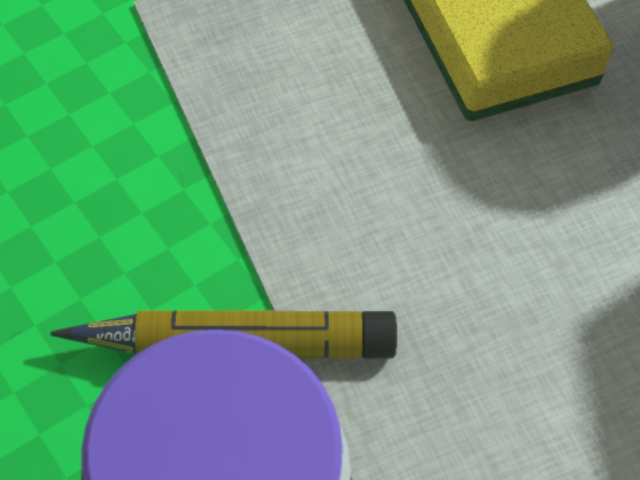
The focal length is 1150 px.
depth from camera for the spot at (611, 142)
0.468 metres
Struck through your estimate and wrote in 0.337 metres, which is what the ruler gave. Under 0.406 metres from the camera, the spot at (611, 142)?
yes
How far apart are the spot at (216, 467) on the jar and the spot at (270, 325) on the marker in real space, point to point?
0.091 metres
